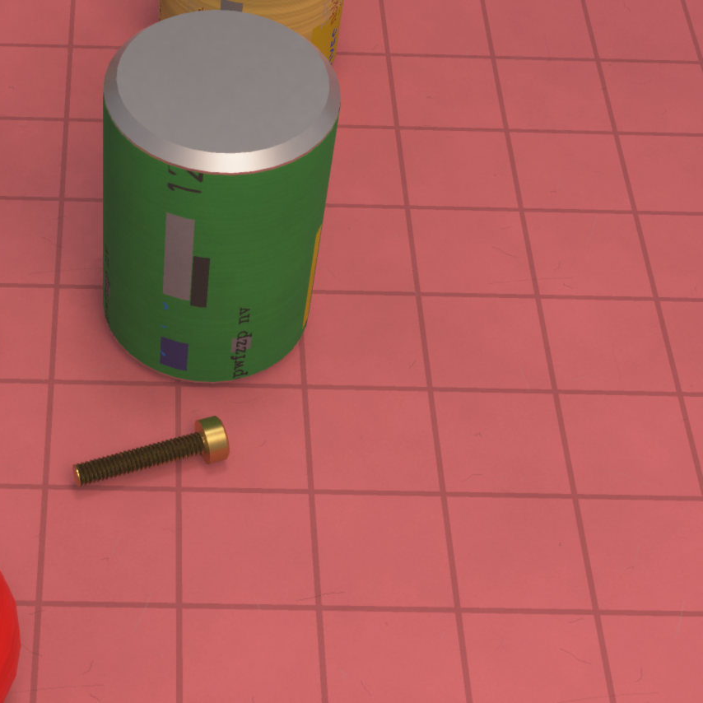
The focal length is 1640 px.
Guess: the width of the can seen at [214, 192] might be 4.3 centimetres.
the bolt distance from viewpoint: 54 centimetres
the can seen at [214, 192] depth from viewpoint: 49.5 centimetres
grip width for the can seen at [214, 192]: 7.2 centimetres
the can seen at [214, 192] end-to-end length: 12.6 centimetres
